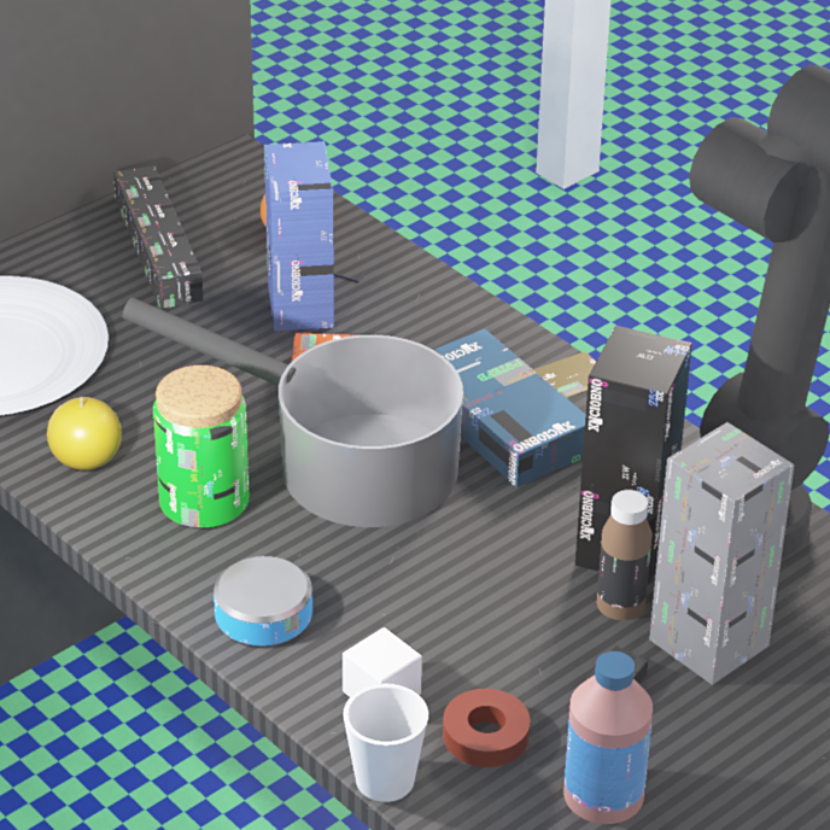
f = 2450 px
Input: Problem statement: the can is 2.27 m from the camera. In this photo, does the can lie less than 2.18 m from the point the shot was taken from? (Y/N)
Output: N
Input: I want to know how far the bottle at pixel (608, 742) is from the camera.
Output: 2.05 m.
